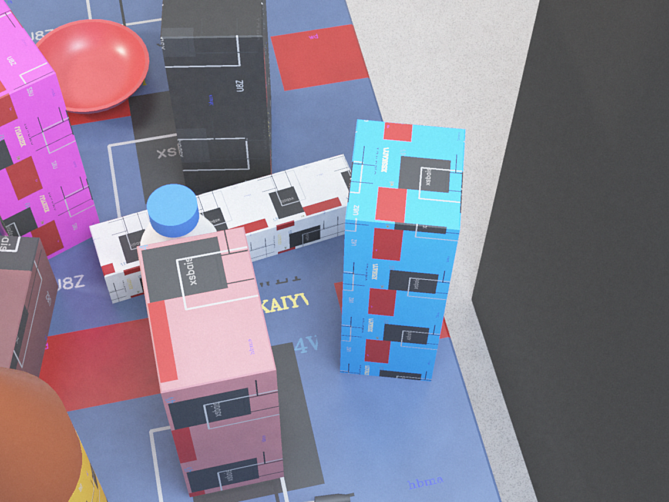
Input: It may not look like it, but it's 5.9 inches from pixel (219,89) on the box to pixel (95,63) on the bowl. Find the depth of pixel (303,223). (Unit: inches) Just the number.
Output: 23.4
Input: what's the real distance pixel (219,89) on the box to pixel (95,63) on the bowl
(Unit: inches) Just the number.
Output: 5.9
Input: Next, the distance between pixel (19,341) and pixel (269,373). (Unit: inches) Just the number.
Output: 5.9
